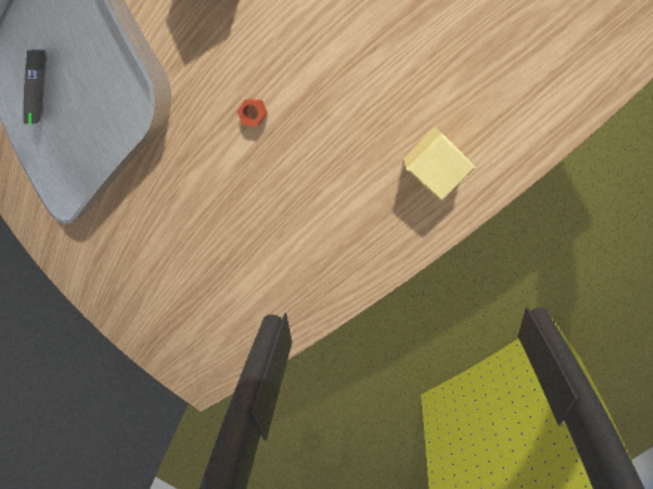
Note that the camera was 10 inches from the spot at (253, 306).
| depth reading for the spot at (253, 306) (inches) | 10 |
